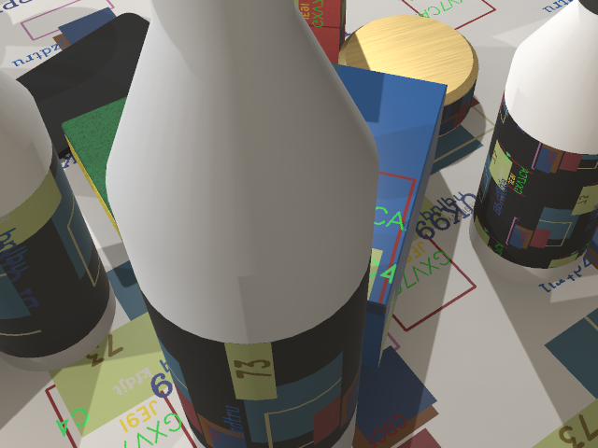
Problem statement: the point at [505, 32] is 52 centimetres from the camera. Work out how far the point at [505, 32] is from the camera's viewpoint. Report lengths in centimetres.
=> 52 centimetres
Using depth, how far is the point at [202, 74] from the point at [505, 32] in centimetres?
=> 40.4 centimetres
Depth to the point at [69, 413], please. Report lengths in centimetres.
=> 36.3 centimetres
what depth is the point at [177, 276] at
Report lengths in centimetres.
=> 19.5 centimetres
